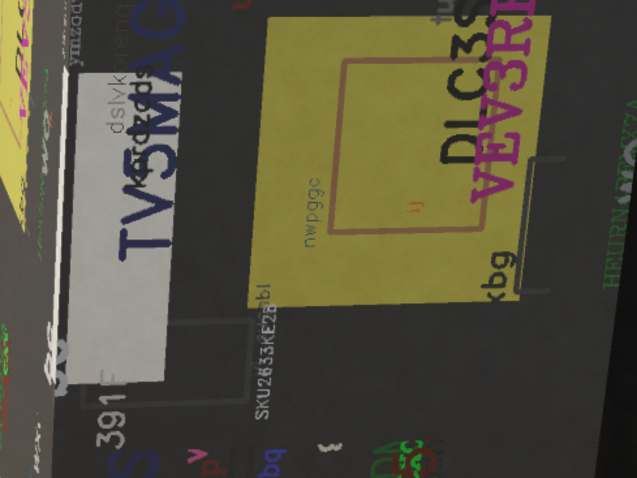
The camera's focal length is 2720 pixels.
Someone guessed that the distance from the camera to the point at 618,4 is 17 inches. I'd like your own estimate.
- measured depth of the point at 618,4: 12.2 inches
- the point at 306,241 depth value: 12.3 inches
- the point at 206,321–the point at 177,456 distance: 0.7 inches
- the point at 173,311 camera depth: 12.2 inches
